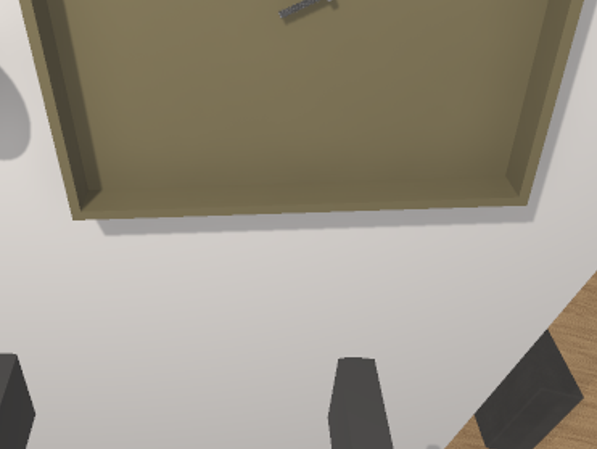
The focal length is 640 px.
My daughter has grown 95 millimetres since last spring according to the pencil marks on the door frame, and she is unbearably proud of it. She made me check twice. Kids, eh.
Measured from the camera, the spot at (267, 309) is 534 millimetres away.
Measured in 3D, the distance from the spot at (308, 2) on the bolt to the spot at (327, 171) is 121 millimetres.
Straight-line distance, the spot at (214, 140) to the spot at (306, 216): 94 millimetres.
